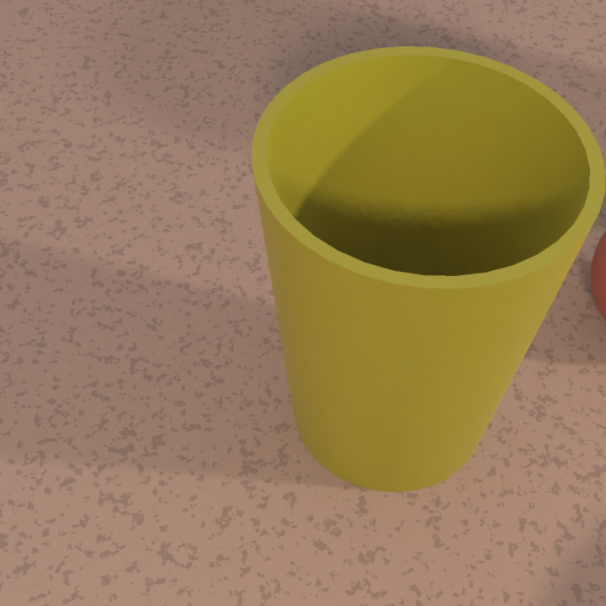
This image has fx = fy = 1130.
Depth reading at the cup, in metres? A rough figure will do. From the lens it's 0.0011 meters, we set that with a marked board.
About 0.27 meters, going by the photo. Is 0.0011 meters a typo?
